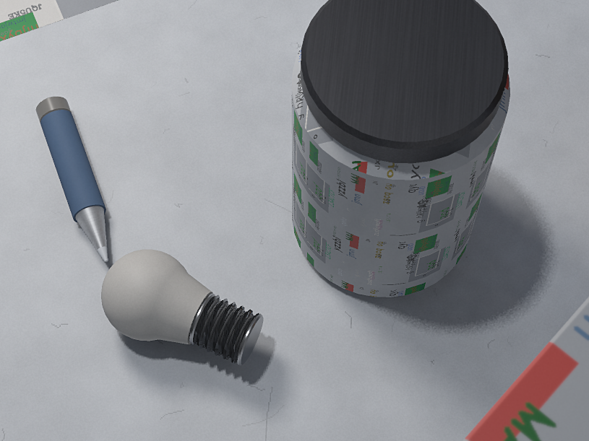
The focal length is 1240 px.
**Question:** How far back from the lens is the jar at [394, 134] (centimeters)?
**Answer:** 46.5

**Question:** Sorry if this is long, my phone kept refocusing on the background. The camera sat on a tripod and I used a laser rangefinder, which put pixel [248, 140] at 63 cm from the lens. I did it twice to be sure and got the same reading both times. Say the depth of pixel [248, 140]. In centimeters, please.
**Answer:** 63

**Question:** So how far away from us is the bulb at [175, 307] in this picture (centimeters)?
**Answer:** 55.2

